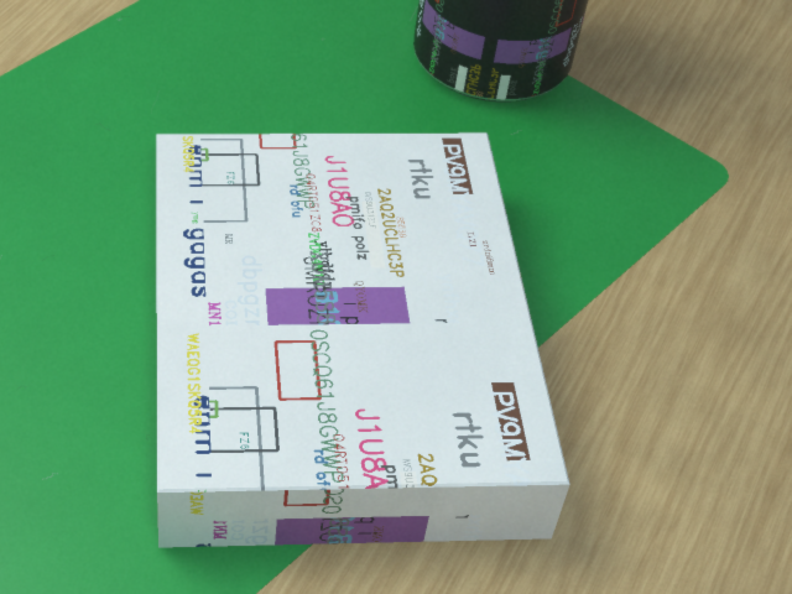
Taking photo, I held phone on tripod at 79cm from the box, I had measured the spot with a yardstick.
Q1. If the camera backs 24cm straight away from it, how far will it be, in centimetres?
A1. 103cm.

